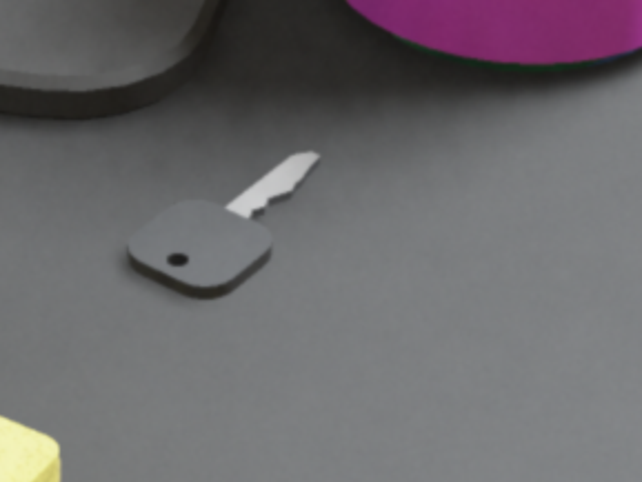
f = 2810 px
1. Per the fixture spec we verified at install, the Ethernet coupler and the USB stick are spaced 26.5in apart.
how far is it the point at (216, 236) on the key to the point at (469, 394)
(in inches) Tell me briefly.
Roughly 2.3in.
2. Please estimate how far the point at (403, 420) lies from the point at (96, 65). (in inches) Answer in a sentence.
The distance is about 4.1in.
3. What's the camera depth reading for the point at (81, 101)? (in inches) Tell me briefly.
Roughly 20.4in from the viewpoint.
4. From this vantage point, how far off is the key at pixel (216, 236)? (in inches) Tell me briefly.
About 19.4in from the camera.
